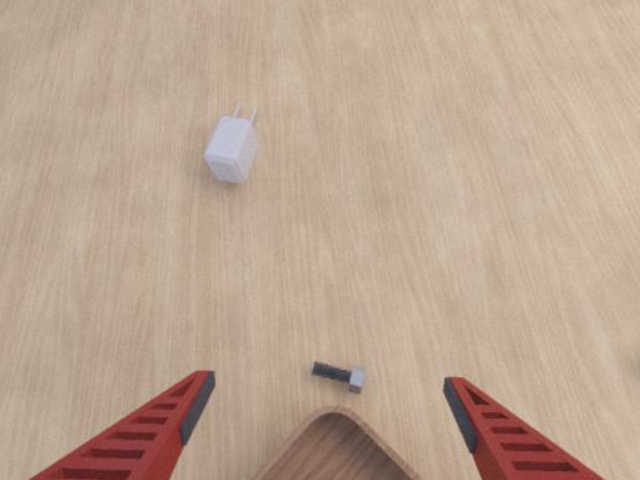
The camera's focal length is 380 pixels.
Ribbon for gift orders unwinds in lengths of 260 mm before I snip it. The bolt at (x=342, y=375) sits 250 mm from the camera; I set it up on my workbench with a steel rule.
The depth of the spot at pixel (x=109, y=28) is 435 mm.
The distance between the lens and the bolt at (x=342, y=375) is 250 mm.
